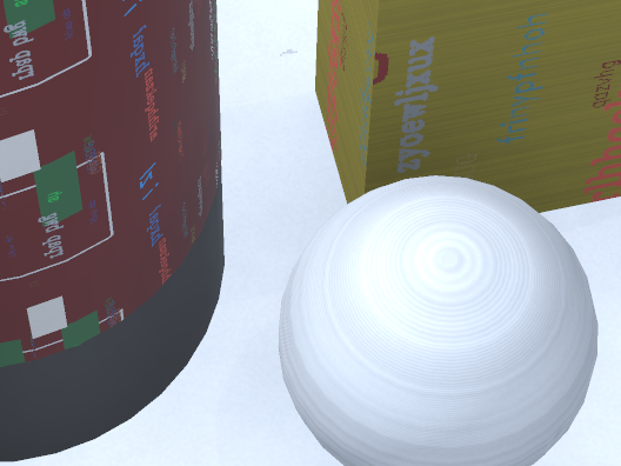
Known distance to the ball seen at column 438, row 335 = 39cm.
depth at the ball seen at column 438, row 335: 39cm.
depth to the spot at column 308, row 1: 49.1cm.
